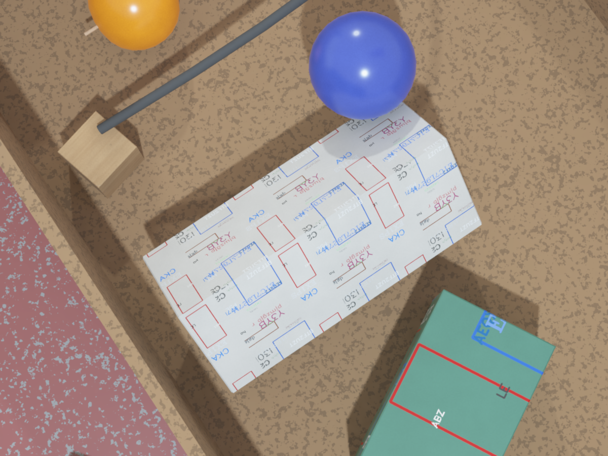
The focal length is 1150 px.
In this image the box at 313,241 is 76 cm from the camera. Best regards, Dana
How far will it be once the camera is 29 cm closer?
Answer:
47 cm
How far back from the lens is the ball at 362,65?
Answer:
roughly 75.7 cm
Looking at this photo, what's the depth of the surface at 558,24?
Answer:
roughly 89.5 cm
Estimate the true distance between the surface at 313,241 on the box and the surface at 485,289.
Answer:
roughly 16.7 cm
